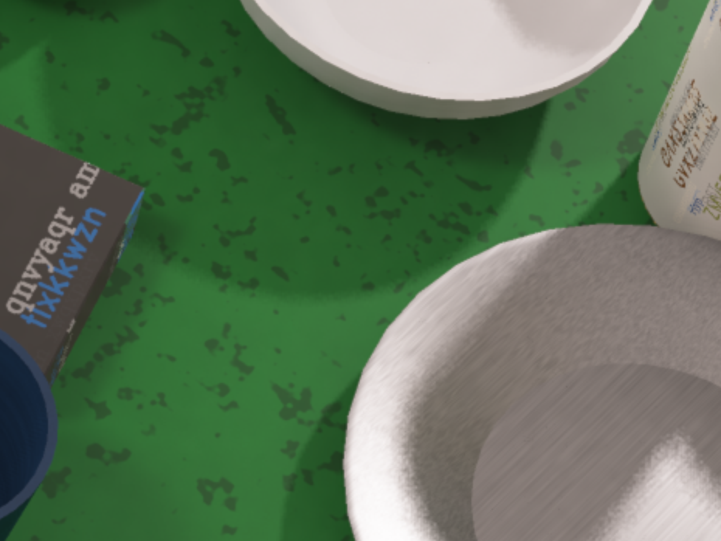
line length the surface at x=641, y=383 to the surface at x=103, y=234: 0.19 m
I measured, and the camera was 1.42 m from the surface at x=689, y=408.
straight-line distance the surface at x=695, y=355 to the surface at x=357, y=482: 0.14 m
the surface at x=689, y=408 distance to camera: 1.42 m
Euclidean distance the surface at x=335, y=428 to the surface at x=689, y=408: 0.12 m
